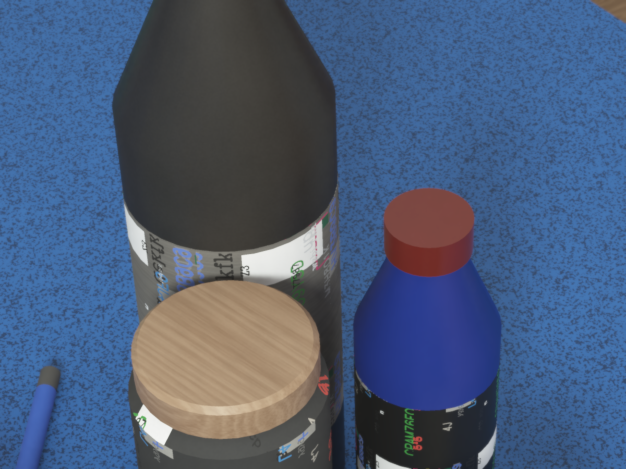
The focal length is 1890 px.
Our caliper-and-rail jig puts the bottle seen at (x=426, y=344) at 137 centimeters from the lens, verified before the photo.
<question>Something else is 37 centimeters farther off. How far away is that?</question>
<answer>174 centimeters</answer>
